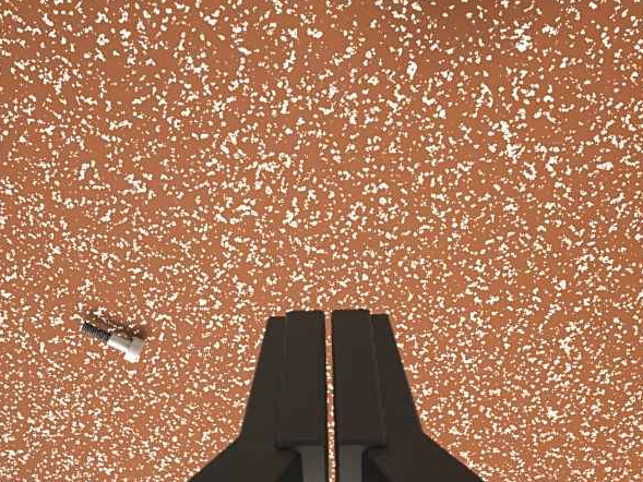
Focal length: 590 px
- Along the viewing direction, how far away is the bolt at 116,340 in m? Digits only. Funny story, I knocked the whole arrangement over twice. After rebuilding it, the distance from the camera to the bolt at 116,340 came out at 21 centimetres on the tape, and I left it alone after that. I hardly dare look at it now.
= 0.21
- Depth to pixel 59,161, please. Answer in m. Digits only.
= 0.185
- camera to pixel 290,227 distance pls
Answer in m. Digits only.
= 0.194
